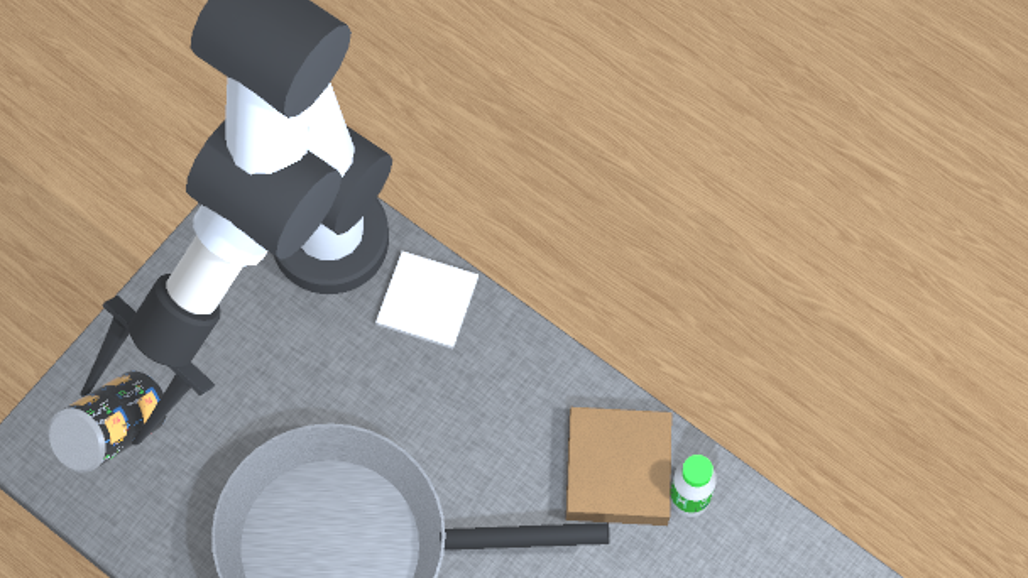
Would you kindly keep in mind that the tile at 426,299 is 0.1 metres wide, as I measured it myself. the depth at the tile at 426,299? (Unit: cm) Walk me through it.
Physical size ≈ 10.0 cm (given)
Opposite edges: (389, 287), (466, 312)
Apparent size = √((466 - 389)² + (312 - 287)²) = 81 px
Focal length ≈ 2610 px
Distance from the camera = focal length · physical size / apparent size = 2610 · 10.0 / 81 = 322.2 cm
